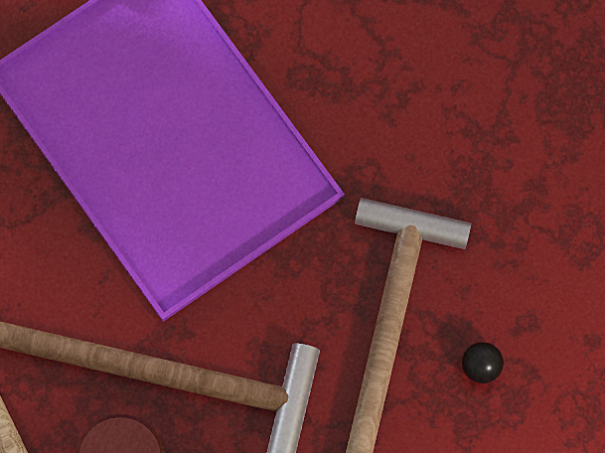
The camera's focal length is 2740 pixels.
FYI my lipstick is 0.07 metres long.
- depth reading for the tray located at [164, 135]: 2.69 metres
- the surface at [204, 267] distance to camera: 2.66 metres
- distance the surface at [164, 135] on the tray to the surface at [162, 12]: 0.13 metres
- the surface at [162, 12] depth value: 2.72 metres
